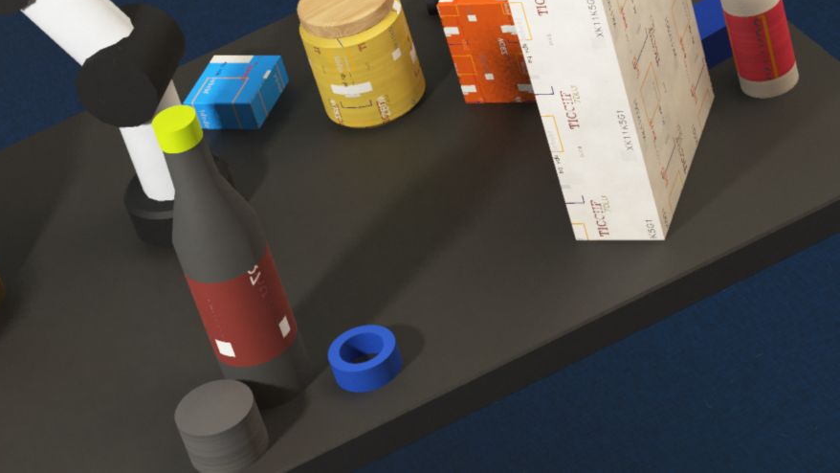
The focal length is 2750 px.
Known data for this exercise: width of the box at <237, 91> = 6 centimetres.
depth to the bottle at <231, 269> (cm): 151
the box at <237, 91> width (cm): 6
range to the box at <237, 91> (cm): 180
